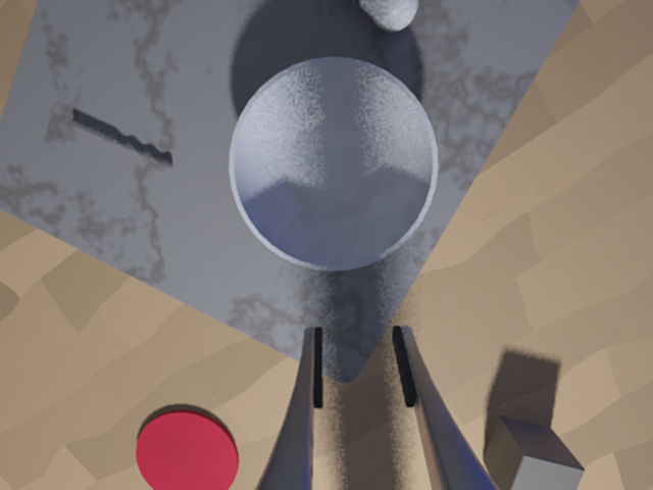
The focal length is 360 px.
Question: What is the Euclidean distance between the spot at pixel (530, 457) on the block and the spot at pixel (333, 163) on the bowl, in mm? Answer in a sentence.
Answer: Taking depth into account, the spot at pixel (530, 457) on the block and the spot at pixel (333, 163) on the bowl are 232 mm apart.

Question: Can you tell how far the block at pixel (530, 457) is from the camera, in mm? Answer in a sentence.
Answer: The camera sees the block at pixel (530, 457) at a depth of 233 mm.

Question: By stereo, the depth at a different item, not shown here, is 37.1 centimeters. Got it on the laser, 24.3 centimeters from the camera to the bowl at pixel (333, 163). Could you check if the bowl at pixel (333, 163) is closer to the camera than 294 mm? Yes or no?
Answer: yes

